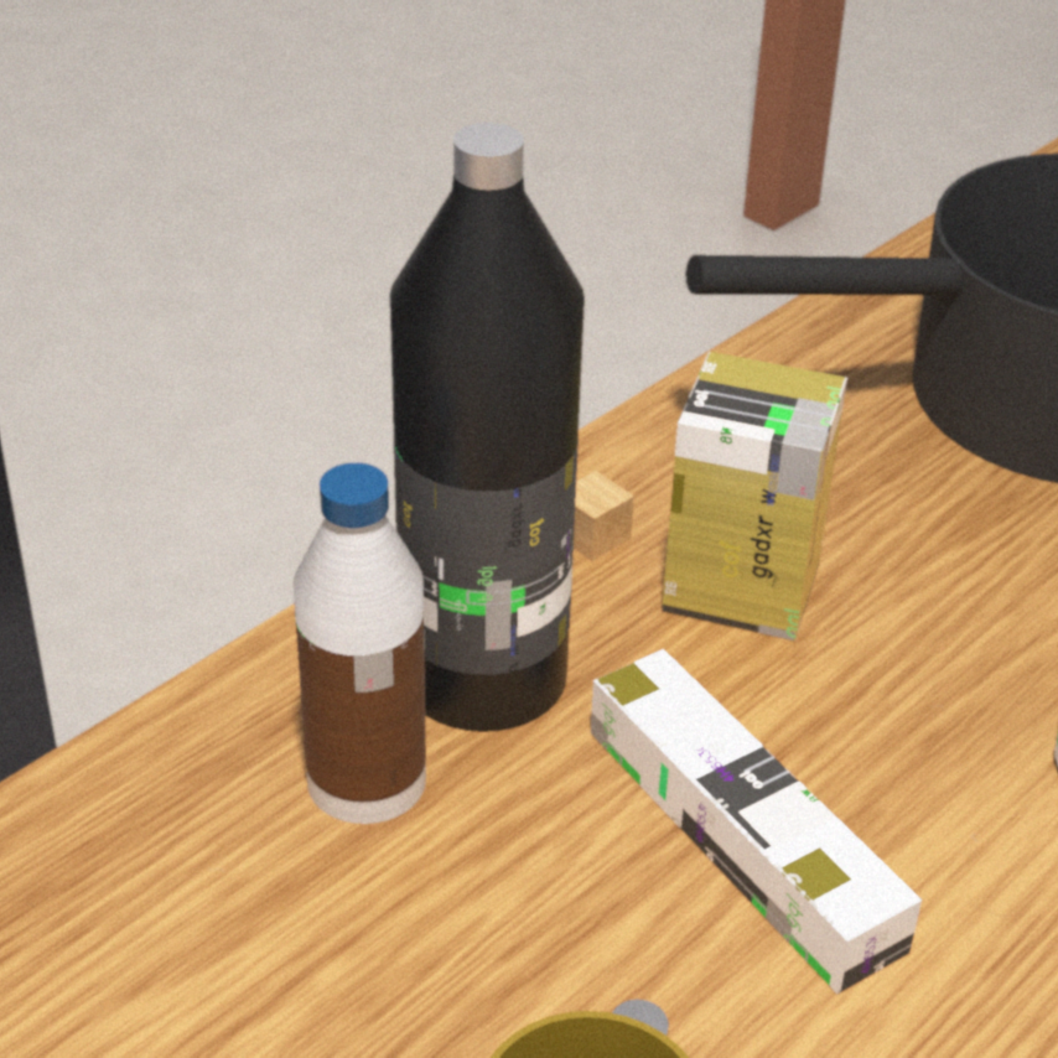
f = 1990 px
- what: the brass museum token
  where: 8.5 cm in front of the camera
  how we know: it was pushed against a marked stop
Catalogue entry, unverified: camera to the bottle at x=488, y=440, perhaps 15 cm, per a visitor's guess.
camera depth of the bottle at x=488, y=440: 89.2 cm
